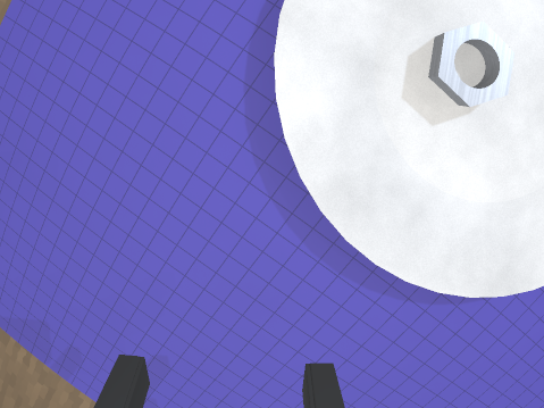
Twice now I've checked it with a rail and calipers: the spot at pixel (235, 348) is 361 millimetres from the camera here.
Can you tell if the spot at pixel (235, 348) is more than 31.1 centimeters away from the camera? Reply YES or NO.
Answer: YES.
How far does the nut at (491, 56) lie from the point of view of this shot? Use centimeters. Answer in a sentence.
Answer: It's 24.7 centimeters away.
